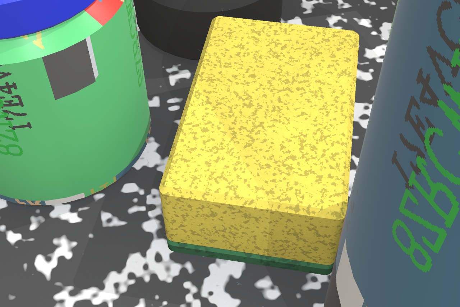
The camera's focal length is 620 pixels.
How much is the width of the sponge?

Around 5.9 cm

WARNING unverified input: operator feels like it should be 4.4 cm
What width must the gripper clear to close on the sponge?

Around 5.9 cm

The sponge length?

Around 9.7 cm

